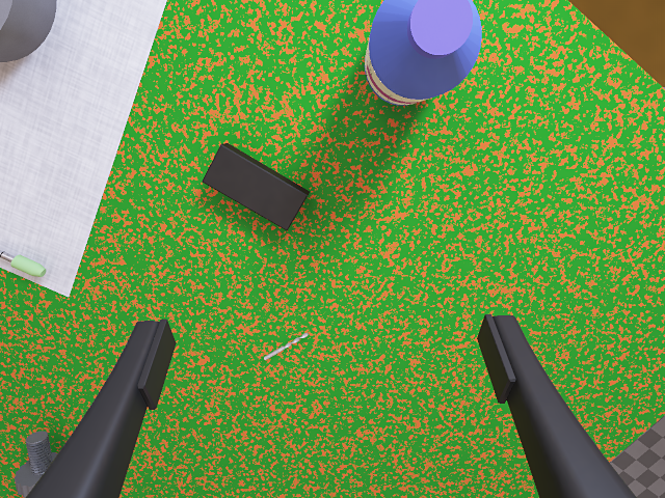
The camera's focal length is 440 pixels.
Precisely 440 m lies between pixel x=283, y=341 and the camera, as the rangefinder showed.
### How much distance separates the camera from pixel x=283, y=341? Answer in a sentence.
440 m can't be right. It looks like about 439 millimeters.

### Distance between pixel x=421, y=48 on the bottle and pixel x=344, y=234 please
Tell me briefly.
Looks like 210 millimeters.

